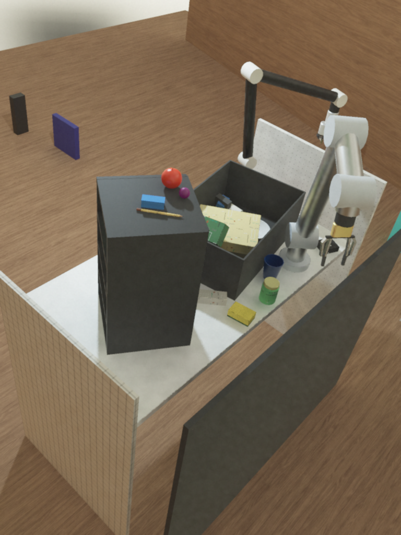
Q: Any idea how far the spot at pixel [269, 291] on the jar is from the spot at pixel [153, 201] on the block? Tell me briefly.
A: Somewhere around 69cm.
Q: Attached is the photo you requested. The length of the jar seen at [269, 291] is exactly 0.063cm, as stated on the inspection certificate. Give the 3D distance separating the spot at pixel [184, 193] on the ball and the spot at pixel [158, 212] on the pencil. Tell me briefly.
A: Approximately 12cm.
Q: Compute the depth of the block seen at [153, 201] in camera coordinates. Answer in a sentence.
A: The block seen at [153, 201] sits about 165cm away.
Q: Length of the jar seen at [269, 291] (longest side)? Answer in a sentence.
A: 0.063cm can't be right. It looks like about 11cm.
